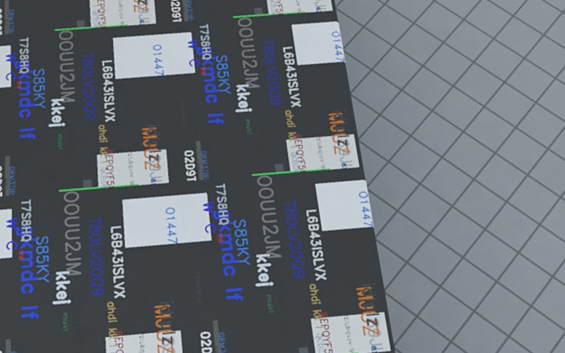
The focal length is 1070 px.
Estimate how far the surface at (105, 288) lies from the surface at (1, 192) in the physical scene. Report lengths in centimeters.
4.3 cm

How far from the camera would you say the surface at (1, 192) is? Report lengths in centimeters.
30.6 cm

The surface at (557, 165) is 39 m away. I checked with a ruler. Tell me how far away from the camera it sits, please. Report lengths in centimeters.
That 39 m doesn't fit this picture. I'd estimate 39.2 cm.

